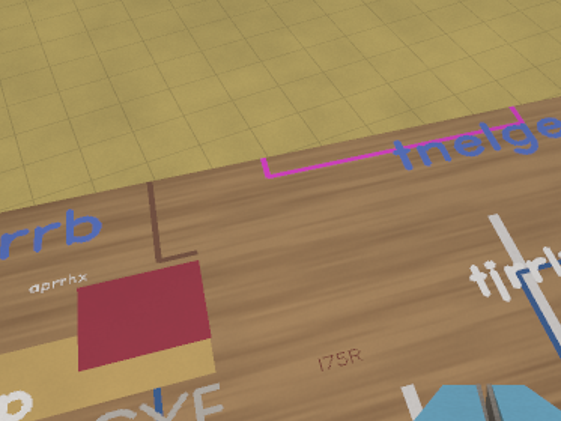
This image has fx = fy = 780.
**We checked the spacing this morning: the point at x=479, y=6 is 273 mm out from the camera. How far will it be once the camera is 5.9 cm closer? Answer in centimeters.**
21.4

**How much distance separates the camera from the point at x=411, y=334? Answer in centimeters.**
17.8

